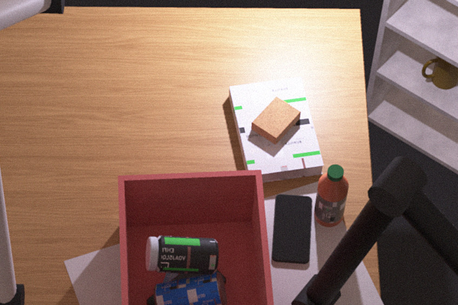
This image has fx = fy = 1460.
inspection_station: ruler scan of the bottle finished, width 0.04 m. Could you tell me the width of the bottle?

0.04 m

